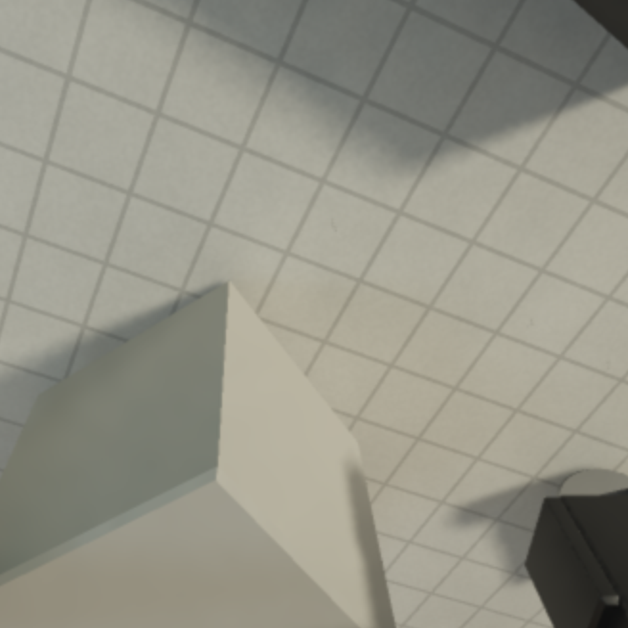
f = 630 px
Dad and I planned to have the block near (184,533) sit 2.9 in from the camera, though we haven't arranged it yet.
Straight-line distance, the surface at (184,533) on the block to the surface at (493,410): 2.6 in.
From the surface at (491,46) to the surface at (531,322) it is 1.8 in.
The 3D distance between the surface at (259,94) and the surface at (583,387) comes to 3 in.
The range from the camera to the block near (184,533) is 2.7 in.
